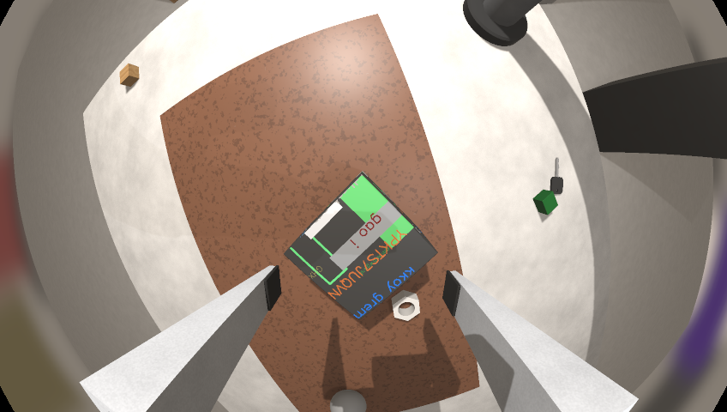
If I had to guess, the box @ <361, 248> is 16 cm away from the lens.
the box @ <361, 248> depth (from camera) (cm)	20.1
